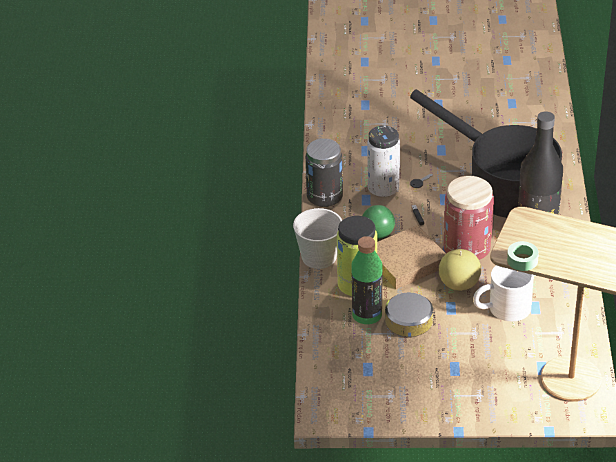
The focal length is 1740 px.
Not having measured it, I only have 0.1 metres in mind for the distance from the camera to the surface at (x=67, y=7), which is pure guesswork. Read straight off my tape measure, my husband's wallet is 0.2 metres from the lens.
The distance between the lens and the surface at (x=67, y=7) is 5.4 metres.
